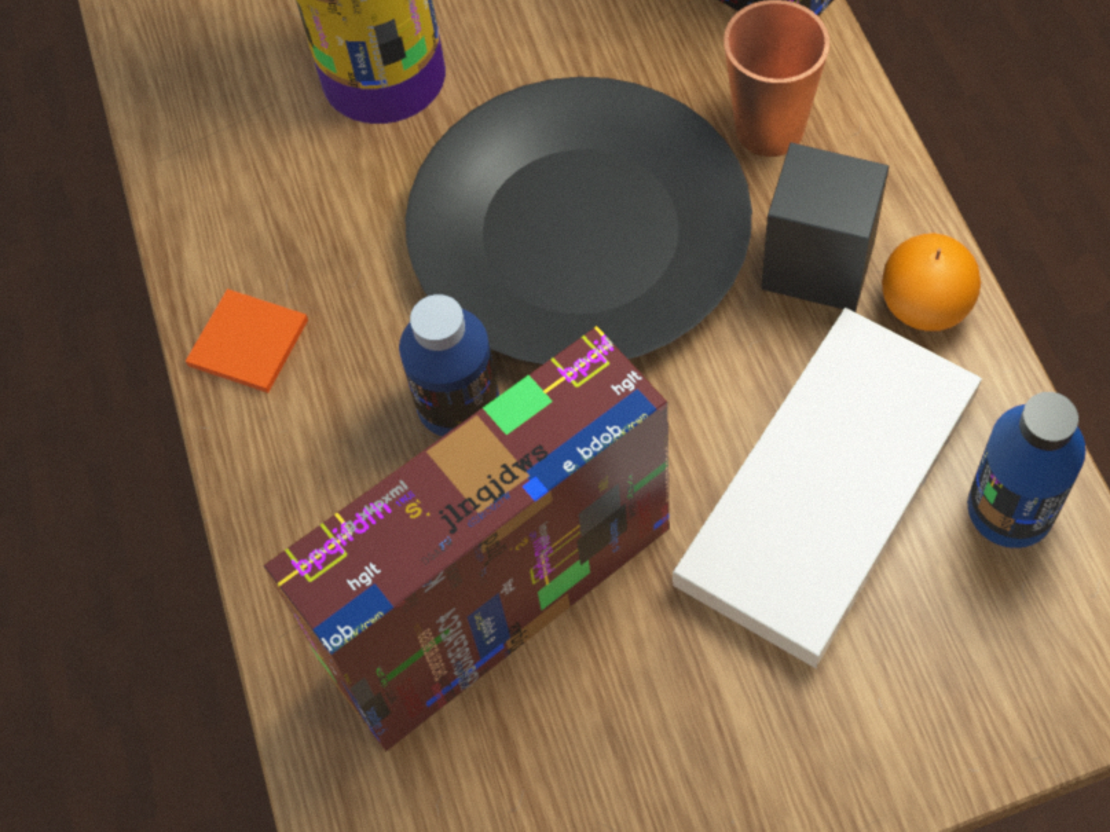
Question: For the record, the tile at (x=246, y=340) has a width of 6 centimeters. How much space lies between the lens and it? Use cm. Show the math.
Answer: True size ≈ 6.0 cm (from the question)
Edge pixels: (206, 326), (289, 354)
Apparent size = √((289 − 206)² + (354 − 326)²) = 88 px
Focal length ≈ 1660 px
Depth = focal length × true size ÷ apparent size = 1660 × 6.0 ÷ 88 = 113.2 cm
